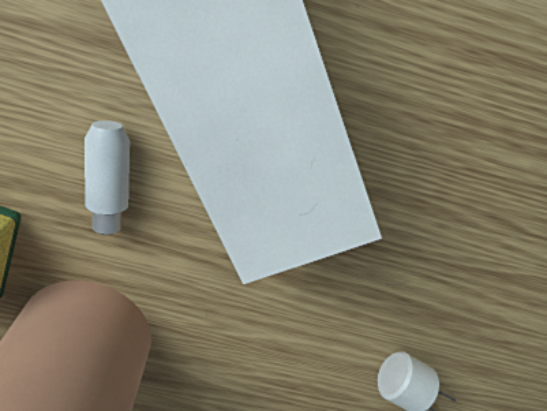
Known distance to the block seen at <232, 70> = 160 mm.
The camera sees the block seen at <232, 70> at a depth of 160 mm.
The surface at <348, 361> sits 296 mm from the camera.
